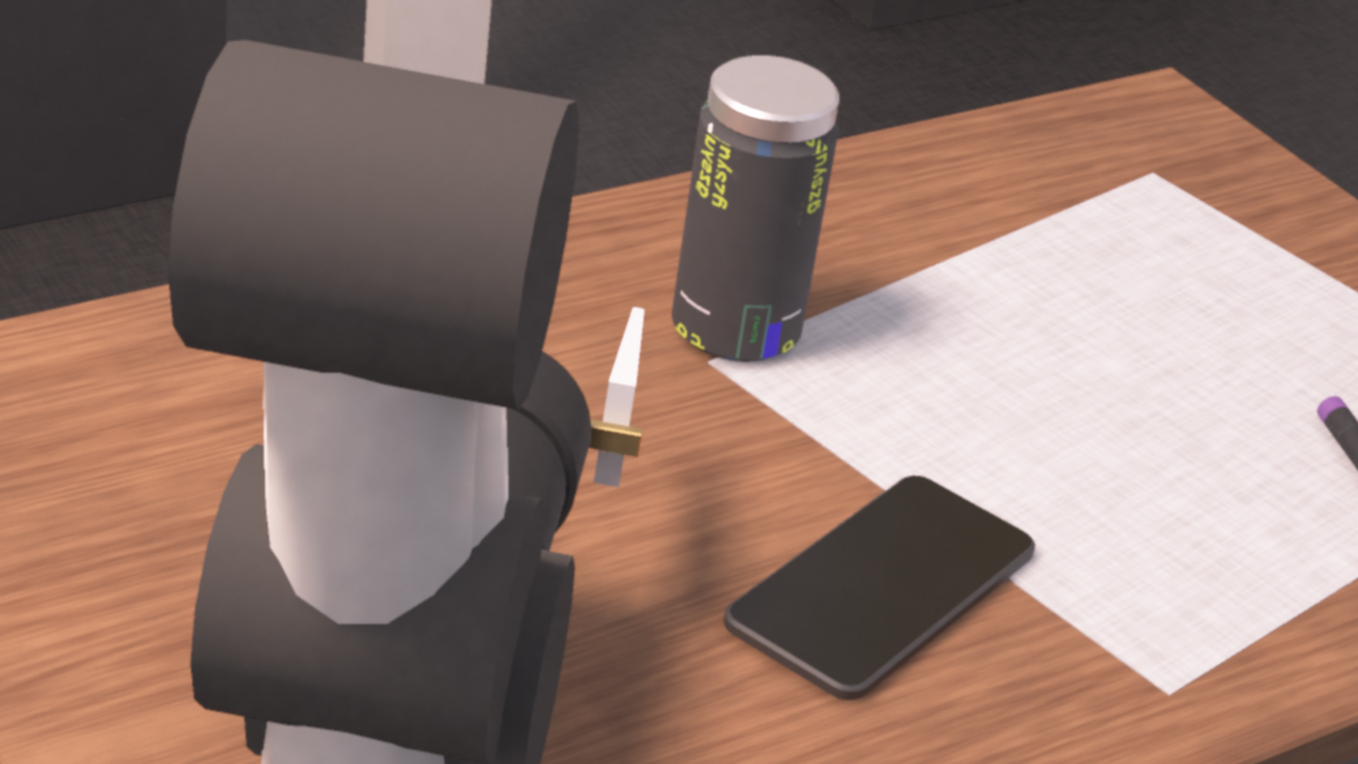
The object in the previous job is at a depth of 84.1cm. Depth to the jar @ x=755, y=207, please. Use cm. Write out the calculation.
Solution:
Real size ≈ 6.6 cm
Endpoints: (689, 199), (822, 218)
Size in pixels = sqrt((822 - 689)^2 + (218 - 199)^2) = 134 px
Focal length ≈ 2570 px
Depth = focal length * real size / size in pixels = 2570 * 6.6 / 134 = 126.6 cm
